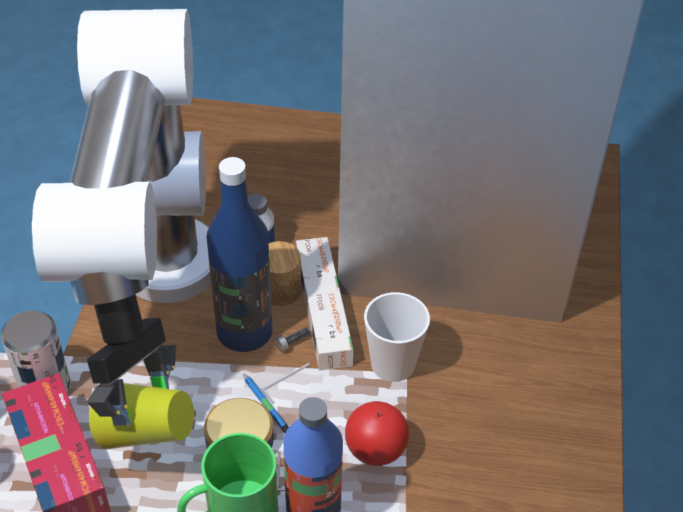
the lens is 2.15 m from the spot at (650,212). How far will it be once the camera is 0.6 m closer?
It works out to 1.55 m.

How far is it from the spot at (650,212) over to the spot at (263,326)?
Straight line: 1.2 m.

